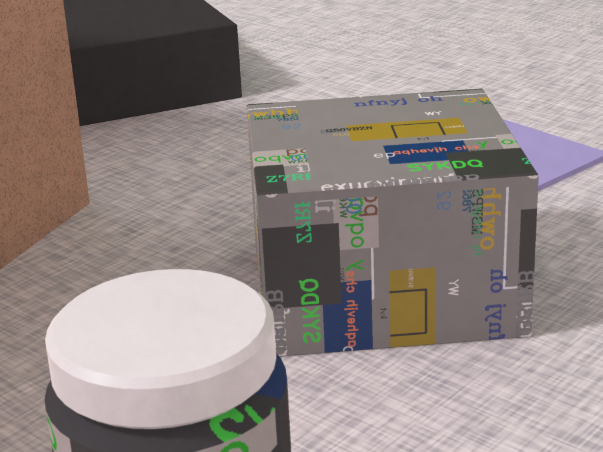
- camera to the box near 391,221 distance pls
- That's 47.3 cm.
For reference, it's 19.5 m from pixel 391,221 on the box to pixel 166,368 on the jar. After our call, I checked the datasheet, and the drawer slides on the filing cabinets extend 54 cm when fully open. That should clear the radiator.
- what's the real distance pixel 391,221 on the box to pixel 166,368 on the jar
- Roughly 19.5 cm. The 19.5 m figure must have the wrong number or unit.
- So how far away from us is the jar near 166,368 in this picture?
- 29.4 cm.
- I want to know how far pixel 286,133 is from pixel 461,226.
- Around 9 cm, point to point.
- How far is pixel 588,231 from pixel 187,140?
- My estimate is 24.9 cm.
